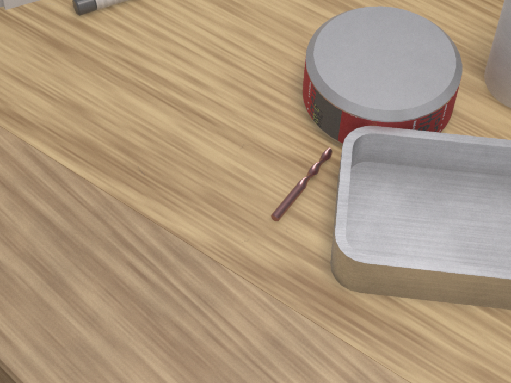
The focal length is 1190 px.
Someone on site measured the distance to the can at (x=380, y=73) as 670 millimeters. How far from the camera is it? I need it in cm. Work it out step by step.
Distance from the camera = 67.0 cm (your figure)
So the depth is 67.0 cm.
